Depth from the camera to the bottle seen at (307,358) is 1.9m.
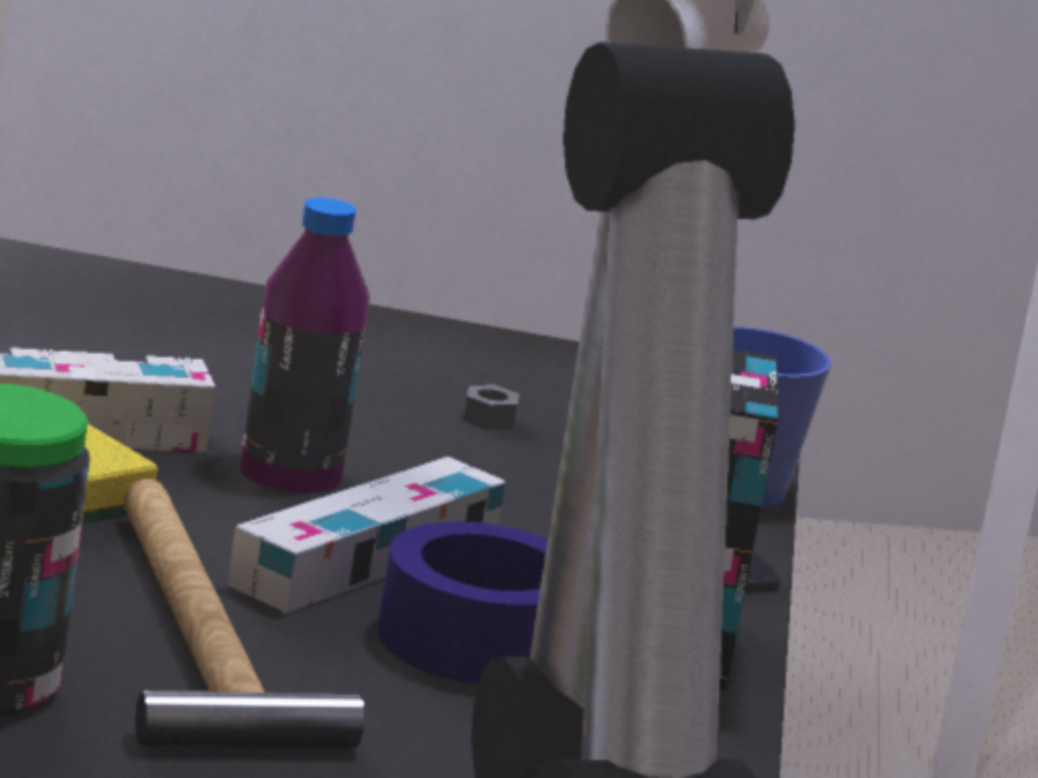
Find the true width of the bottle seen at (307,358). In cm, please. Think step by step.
Distance ~ 190.0 cm, as given
Edges: (258, 337), (360, 352)
Size in pixels = sqrt((360 - 258)**2 + (352 - 337)**2) = 103 px
Focal length ~ 3710 px
True size = distance * size in pixels / focal length = 190.0 * 103 / 3710 = 5.3 cm
